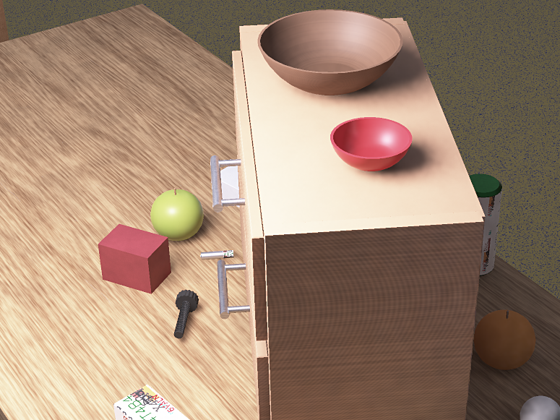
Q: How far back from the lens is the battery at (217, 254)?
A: 62.4 in.
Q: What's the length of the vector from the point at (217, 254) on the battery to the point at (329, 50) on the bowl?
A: 14.1 in.
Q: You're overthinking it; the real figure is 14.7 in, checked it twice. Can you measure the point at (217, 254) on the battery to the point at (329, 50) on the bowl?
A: 14.7 in.
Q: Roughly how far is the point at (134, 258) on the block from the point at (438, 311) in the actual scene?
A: 20.5 in.
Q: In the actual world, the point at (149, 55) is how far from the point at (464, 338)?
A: 45.5 in.
